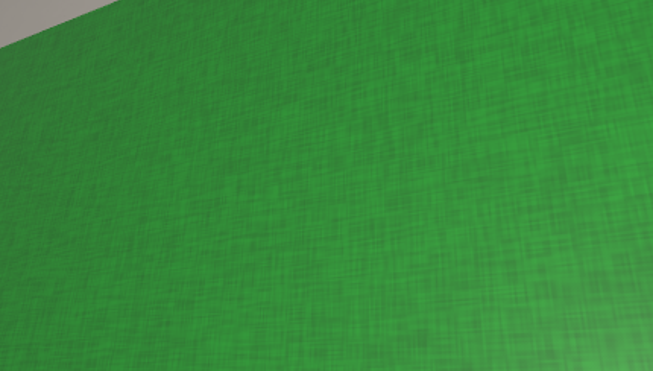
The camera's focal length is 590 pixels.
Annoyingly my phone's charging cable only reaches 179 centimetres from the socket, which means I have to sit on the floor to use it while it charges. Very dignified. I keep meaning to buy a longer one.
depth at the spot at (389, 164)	29.3 centimetres
